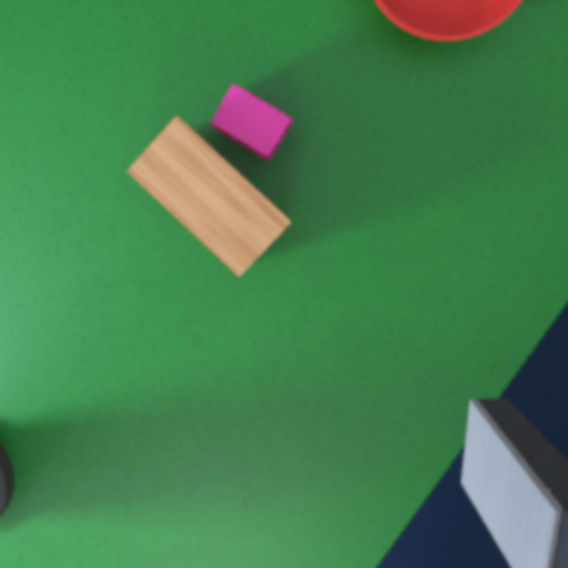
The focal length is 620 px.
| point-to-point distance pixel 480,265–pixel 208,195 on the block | 208 millimeters. |
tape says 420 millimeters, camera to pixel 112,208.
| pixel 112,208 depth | 420 millimeters. |
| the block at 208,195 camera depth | 351 millimeters. |
